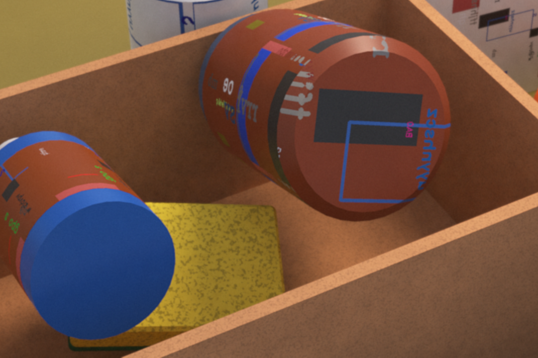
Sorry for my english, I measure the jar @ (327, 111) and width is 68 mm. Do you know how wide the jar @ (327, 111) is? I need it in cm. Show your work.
Actual span = 6.8 cm (your figure)
No estimate is needed, so the answer is 6.8 cm.
